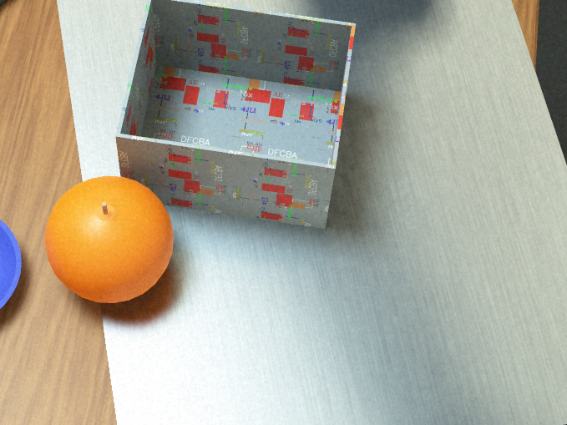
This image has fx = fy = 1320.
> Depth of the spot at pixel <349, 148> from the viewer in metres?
approximately 0.821 meters
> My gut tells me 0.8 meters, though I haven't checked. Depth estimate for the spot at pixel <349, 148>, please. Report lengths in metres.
approximately 0.821 meters
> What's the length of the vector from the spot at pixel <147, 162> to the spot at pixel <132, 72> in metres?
approximately 0.052 meters
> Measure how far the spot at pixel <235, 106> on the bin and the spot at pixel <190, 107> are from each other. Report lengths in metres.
approximately 0.028 meters
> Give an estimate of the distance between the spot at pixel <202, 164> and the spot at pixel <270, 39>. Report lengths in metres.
approximately 0.1 meters
